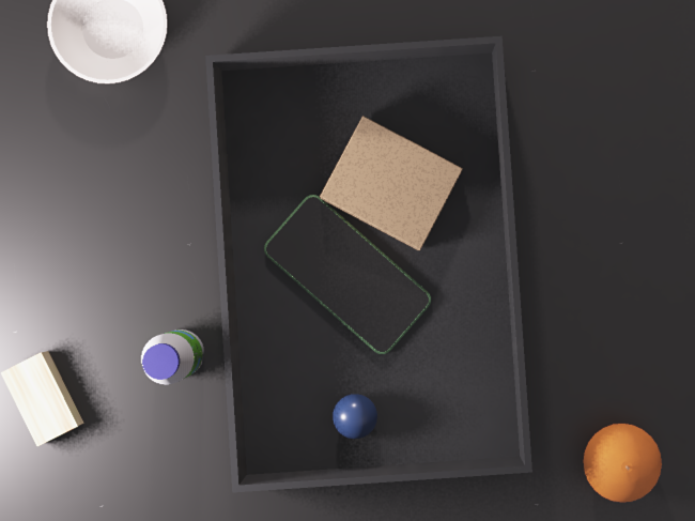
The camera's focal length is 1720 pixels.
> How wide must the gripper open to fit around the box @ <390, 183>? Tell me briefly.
The box @ <390, 183> measures 0.1 m across.
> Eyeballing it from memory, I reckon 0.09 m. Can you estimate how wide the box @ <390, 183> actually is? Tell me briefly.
Edge to edge, the box @ <390, 183> spans 0.1 m.
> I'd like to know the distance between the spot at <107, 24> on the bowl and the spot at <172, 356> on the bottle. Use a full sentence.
A straight line from the spot at <107, 24> on the bowl to the spot at <172, 356> on the bottle would be 0.33 m long.
